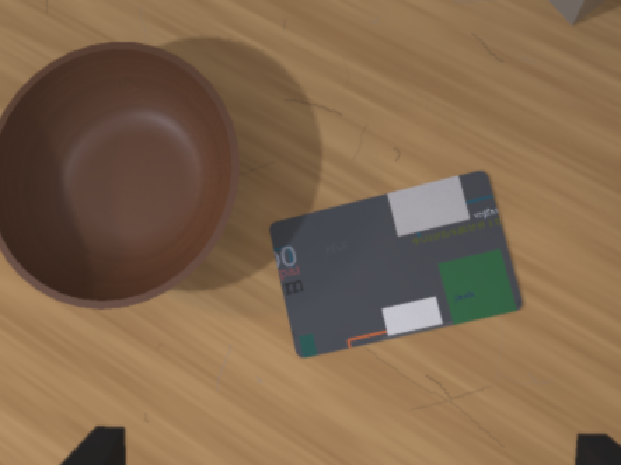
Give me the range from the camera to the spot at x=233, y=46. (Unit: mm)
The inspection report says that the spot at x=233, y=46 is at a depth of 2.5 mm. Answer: It looks closer to 303 mm, so I'd double-check that 2.5 mm.
